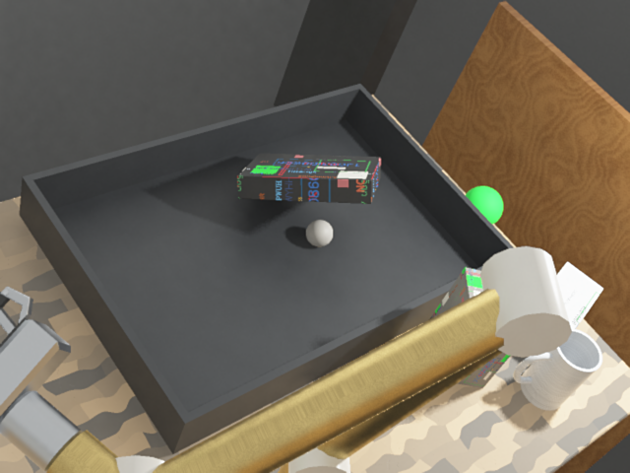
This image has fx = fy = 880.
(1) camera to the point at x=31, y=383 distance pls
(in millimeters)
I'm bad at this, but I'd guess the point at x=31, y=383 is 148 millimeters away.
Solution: 678
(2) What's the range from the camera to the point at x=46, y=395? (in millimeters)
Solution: 1026
